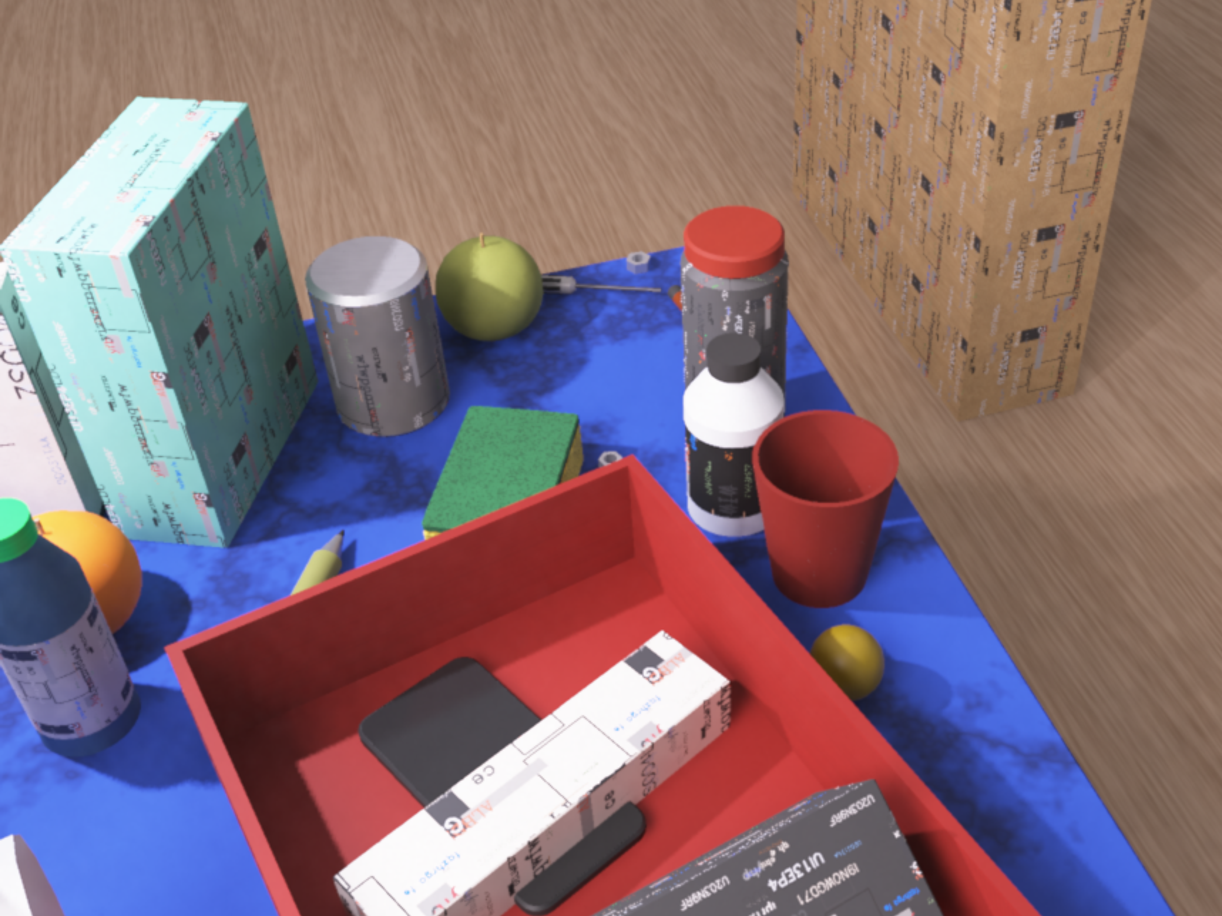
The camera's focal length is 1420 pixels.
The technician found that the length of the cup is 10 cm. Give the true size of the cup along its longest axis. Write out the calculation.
Physical size = 10.0 cm, as given
Answer: 10.0 cm
